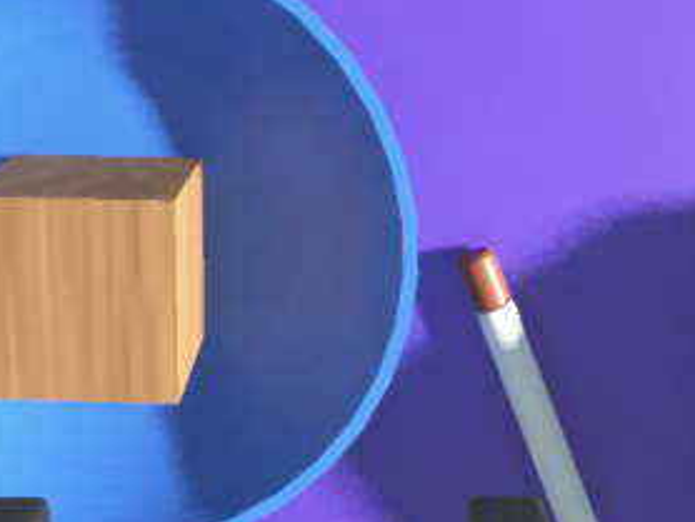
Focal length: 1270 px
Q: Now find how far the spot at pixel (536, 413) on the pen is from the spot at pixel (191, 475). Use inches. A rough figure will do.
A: 3 inches.
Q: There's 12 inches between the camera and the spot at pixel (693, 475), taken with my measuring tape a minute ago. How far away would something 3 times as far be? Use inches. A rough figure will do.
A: 36 inches.
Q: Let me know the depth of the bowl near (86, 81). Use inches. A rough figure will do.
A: 11 inches.
